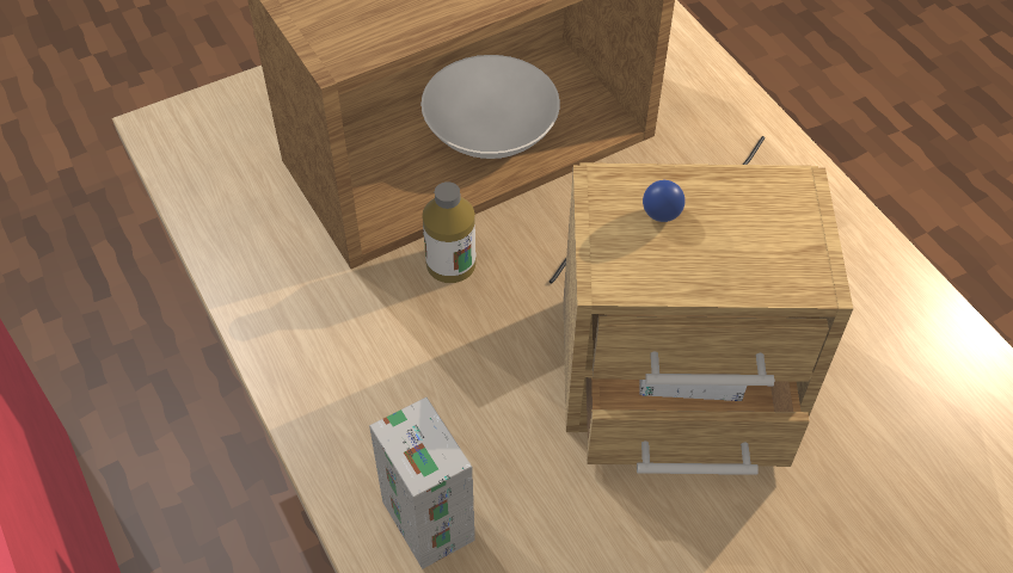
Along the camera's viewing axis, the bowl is 163.6 cm out.
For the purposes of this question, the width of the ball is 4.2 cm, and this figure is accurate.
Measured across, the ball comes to 4.2 cm.
